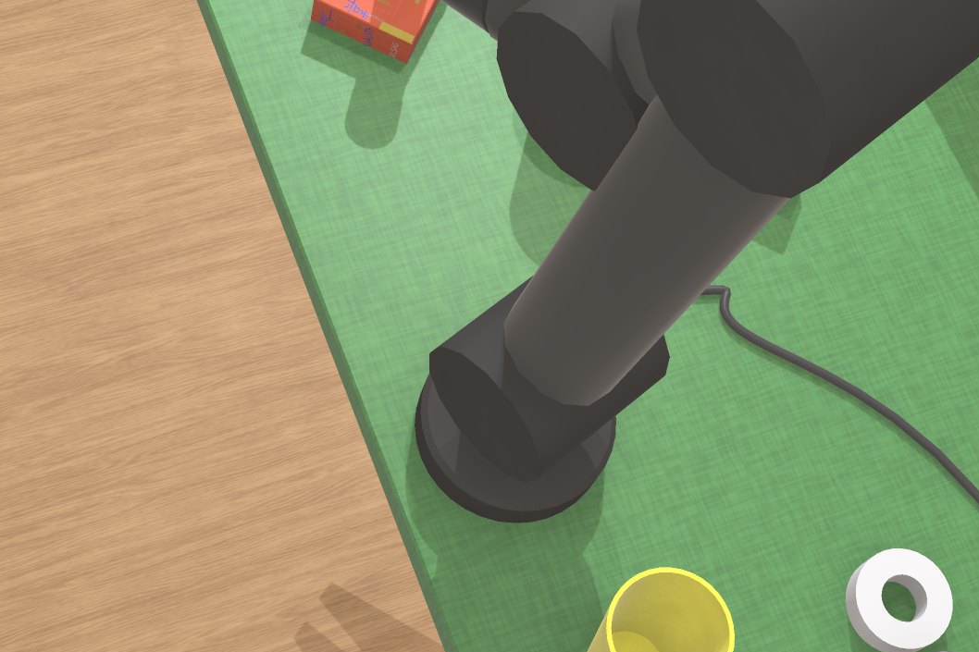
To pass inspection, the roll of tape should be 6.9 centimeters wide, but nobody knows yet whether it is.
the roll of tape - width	7.2 centimeters
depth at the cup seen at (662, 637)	114.7 centimeters
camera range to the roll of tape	119.9 centimeters
